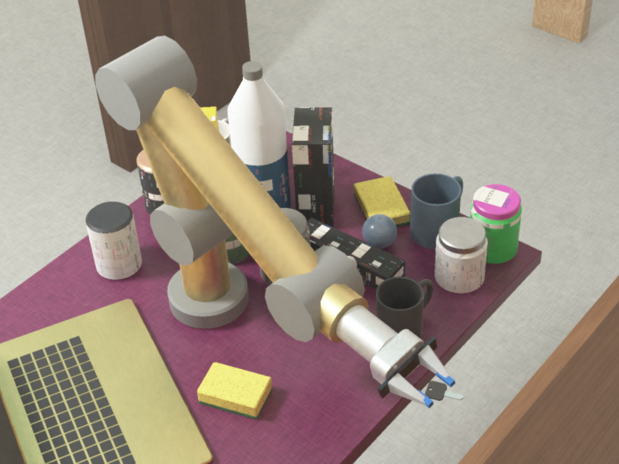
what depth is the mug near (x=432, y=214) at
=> approx. 1.79 m
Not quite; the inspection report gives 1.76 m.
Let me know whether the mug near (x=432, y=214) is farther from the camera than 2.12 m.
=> no
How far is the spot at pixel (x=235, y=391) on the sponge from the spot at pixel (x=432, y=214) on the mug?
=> approx. 0.43 m
